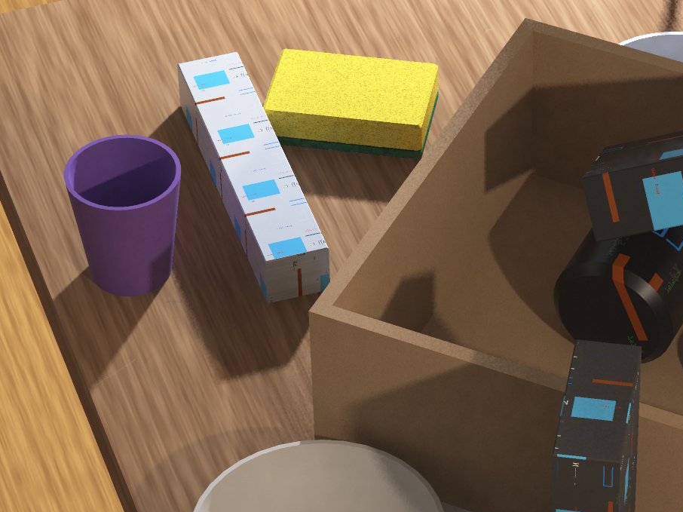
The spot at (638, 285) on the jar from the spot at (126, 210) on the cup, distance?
approx. 0.31 metres
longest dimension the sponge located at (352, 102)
approx. 0.11 metres
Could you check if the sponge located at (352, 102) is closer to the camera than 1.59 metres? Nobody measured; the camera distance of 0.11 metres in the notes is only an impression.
no
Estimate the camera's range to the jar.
approx. 2.06 metres
